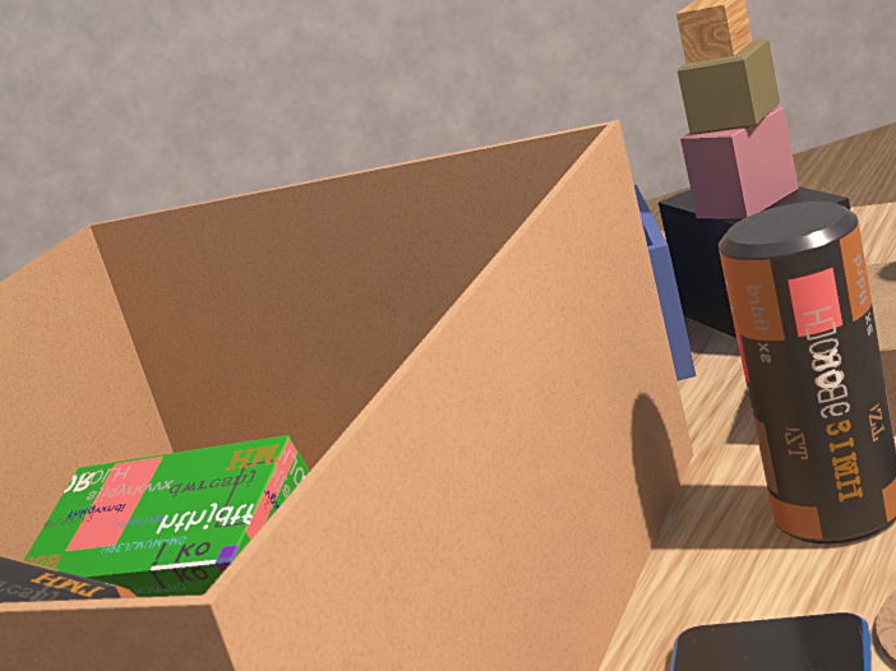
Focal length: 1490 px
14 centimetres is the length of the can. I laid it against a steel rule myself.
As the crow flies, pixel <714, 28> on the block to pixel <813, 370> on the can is 27 centimetres.
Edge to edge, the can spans 5 centimetres.
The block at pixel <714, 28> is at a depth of 78 centimetres.
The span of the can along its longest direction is 14 centimetres.
